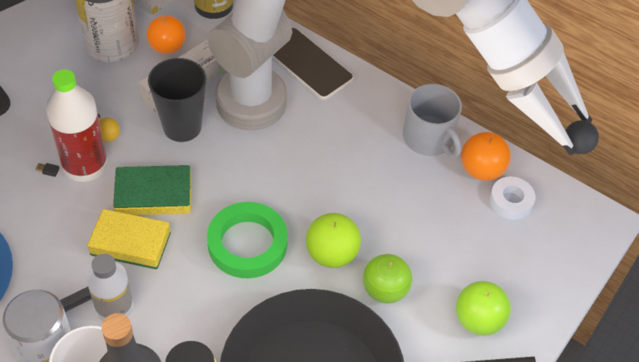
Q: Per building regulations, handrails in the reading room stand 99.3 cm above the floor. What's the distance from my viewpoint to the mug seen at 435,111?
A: 155.9 cm.
